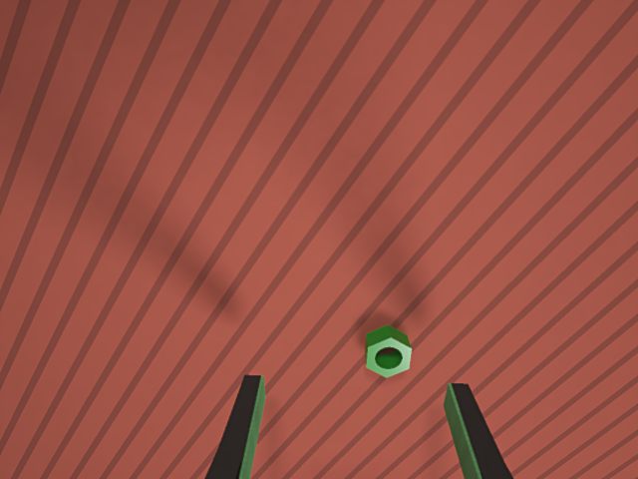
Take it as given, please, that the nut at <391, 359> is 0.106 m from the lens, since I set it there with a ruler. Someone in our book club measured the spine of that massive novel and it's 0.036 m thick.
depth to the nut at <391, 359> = 0.106 m.
